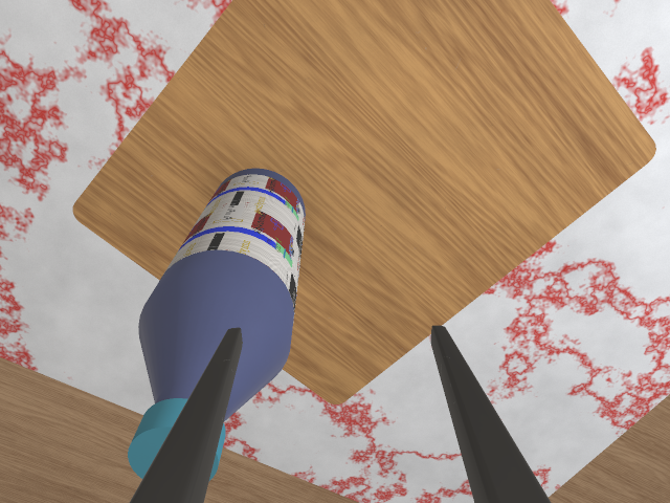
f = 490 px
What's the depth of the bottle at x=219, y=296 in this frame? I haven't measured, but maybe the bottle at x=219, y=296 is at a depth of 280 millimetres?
202 millimetres.

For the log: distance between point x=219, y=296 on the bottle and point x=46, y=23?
233 millimetres.

